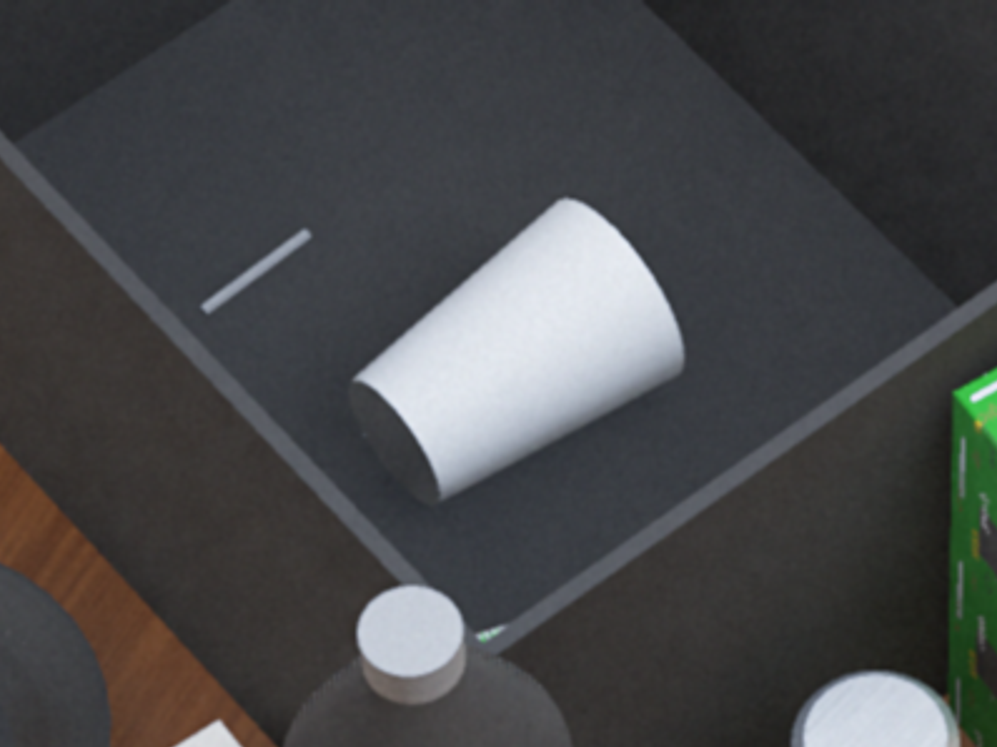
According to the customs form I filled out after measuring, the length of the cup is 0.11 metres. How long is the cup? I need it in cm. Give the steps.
True size = 11.0 cm (given)
So the length is 11.0 cm.
